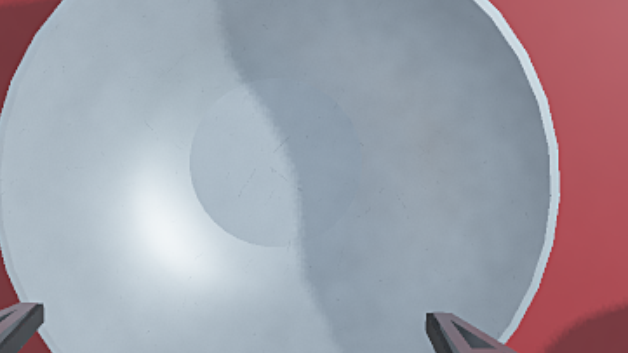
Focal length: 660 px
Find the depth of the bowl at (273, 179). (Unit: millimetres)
Approx. 304 mm.

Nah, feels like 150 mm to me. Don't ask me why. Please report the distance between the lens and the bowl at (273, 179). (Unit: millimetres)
Approx. 304 mm.

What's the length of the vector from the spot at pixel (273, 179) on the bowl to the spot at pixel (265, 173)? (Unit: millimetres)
Approx. 5 mm.

